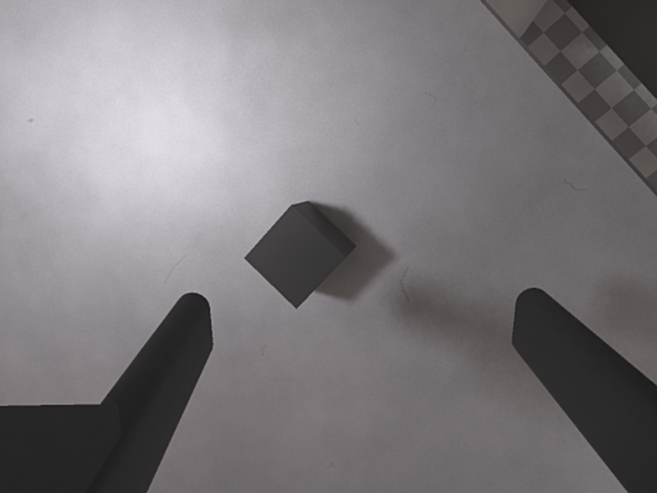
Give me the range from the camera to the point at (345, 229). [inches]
8.2 inches

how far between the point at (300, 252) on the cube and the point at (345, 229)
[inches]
1.3 inches

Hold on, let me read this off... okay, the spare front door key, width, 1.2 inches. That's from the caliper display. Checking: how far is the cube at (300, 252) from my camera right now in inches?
7.2 inches

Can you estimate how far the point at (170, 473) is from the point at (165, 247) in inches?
4.6 inches

